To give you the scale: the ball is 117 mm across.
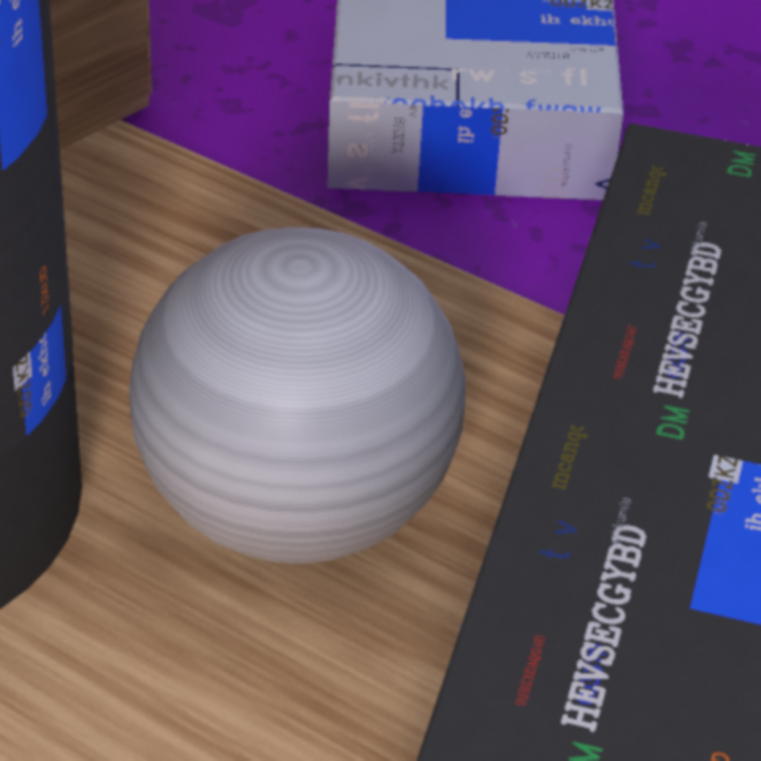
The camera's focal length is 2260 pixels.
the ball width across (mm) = 117
